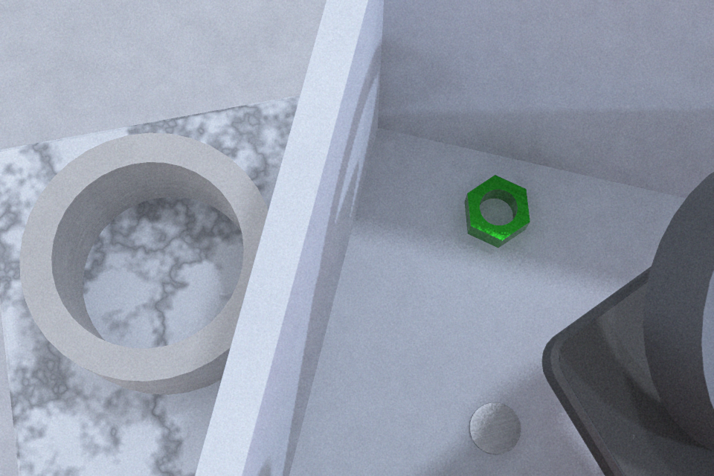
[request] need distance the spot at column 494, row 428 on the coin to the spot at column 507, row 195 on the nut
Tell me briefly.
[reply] Approximately 10 cm.
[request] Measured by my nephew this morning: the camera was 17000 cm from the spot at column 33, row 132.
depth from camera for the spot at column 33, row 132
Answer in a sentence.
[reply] That 17000 cm doesn't fit this picture. I'd estimate 134.2 cm.
